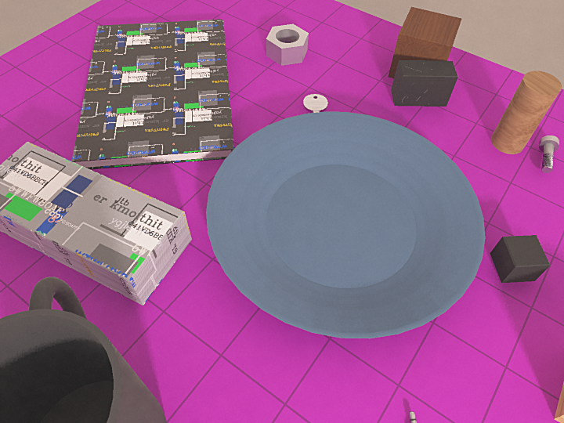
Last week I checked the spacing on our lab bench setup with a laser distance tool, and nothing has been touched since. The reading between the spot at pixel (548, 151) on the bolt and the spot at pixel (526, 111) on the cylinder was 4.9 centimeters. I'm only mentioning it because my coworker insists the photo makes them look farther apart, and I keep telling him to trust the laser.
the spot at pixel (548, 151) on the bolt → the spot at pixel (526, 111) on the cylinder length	4.9 centimeters
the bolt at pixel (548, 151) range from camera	39 centimeters
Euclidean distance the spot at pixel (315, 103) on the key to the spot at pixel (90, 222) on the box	22.9 centimeters
